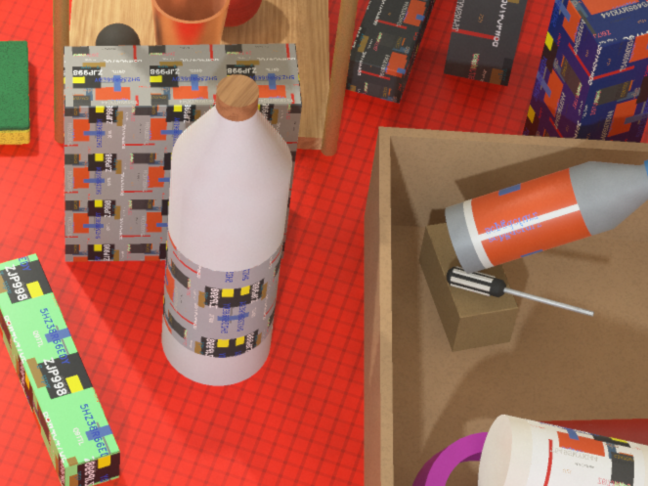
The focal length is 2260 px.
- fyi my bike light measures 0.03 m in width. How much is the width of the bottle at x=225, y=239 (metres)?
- About 0.09 m.
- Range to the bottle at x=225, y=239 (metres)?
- Maybe 1.65 m.
